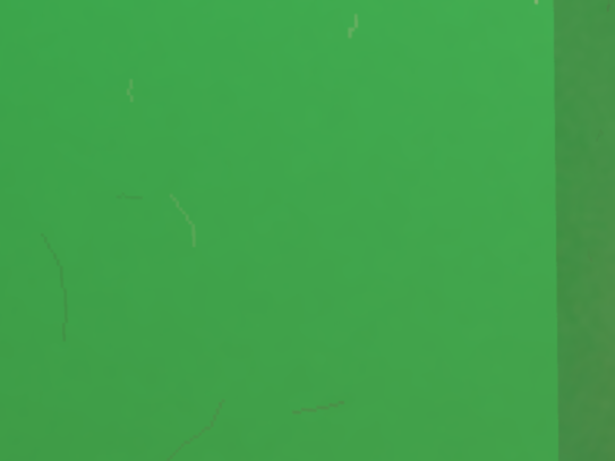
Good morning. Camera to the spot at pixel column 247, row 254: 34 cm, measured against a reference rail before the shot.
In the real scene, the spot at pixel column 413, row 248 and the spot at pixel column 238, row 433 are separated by 3.3 cm, point to point.
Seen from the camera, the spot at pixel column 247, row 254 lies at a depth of 34 cm.
